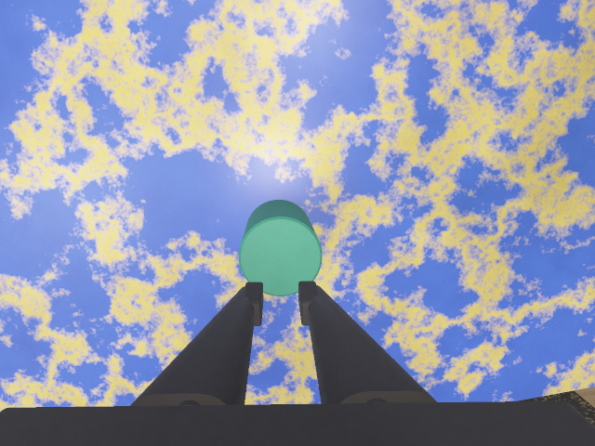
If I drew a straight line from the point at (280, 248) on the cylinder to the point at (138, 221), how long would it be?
0.128 metres
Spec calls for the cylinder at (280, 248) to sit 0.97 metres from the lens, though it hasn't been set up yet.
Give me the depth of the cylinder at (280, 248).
0.225 metres
